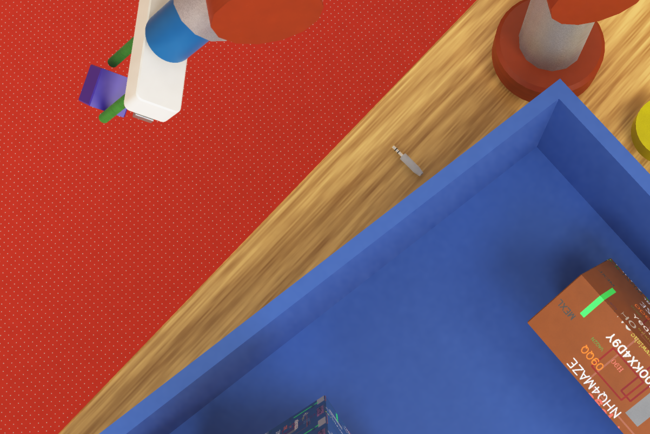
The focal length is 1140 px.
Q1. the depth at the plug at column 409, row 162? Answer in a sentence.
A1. That's 109.7 cm.

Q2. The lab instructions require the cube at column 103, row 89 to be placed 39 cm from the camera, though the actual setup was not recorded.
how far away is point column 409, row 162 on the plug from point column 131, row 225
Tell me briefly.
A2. Close to 105.6 cm.

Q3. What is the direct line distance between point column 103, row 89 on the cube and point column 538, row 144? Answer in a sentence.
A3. The distance is about 41.5 cm.

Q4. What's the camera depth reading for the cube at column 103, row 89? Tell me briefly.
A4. Depth: 99.7 cm.

